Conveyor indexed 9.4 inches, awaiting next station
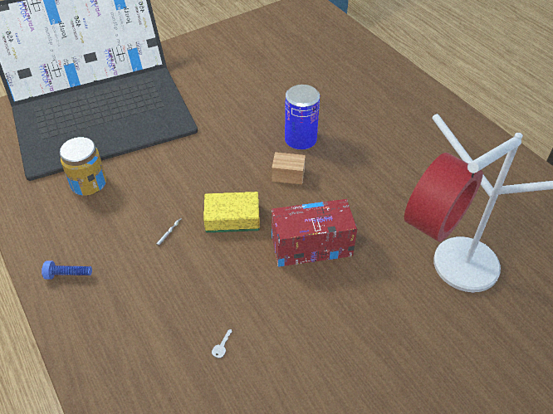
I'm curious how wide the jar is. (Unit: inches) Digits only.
2.6

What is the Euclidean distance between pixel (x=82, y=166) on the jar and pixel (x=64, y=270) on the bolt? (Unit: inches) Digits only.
7.6

